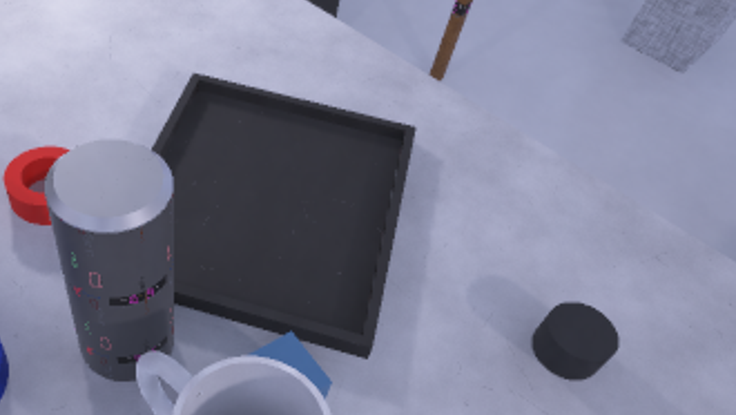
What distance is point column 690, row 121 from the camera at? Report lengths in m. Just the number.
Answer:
2.253
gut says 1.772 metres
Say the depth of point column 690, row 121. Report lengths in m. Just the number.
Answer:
2.253
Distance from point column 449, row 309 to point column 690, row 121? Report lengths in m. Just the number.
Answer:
2.044
